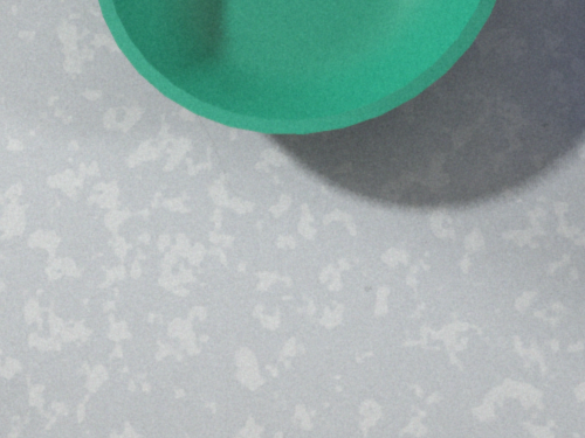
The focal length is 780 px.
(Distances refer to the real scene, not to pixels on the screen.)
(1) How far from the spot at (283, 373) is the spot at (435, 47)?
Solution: That's roughly 7.7 centimeters.
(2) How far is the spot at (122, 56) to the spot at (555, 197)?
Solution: They're about 10.6 centimeters apart.
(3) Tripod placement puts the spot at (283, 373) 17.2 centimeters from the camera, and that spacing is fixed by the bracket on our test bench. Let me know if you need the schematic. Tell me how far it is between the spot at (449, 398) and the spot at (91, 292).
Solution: It comes to 8.3 centimeters.
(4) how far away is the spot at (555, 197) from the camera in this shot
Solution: Depth: 17.4 centimeters.
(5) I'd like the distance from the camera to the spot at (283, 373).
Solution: Depth: 17.2 centimeters.
